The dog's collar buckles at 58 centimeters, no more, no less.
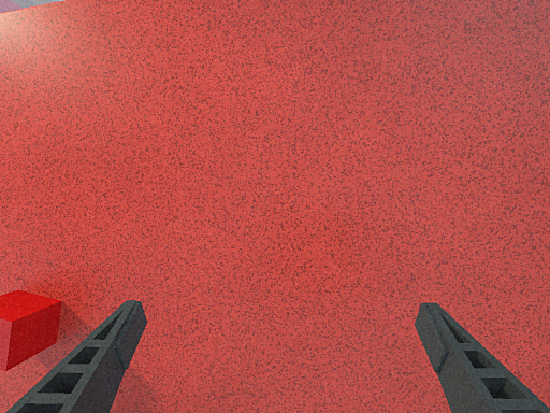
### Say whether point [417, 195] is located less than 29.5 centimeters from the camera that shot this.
Yes.

